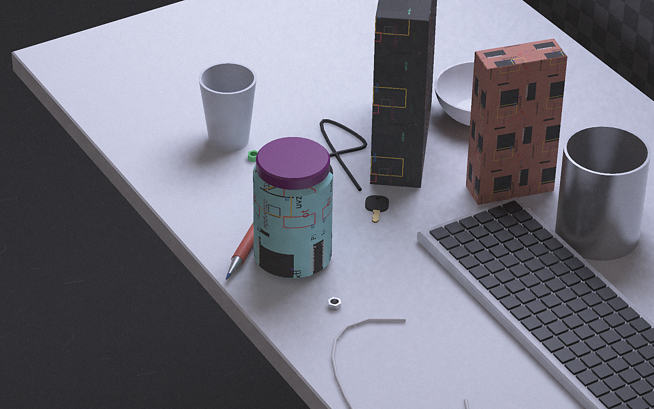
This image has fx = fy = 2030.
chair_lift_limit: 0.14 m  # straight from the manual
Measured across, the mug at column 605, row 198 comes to 0.09 m.
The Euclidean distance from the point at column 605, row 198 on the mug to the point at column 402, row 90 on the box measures 0.25 m.
